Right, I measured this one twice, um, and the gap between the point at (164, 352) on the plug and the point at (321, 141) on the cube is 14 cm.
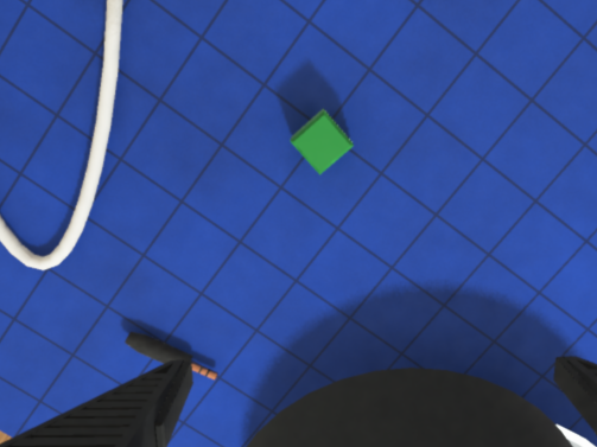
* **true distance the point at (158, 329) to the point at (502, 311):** 19 cm
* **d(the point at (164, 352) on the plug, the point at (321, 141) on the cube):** 14 cm
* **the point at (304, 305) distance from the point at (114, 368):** 11 cm
